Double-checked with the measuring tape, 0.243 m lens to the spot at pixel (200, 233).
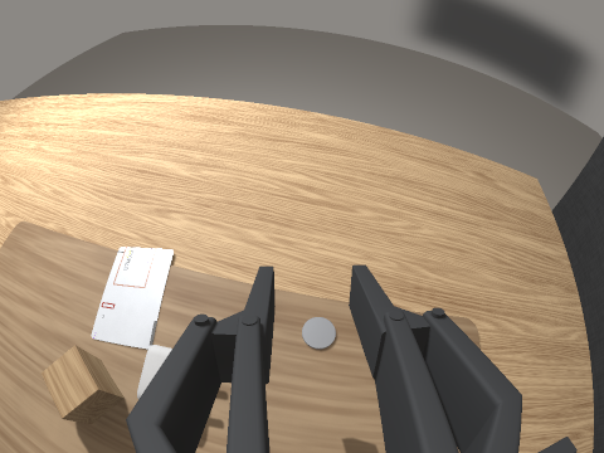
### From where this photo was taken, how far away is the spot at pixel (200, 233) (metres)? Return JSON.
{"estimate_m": 0.243}

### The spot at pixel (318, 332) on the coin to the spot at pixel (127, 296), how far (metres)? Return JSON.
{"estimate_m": 0.147}

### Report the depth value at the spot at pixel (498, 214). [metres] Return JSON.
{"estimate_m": 0.289}

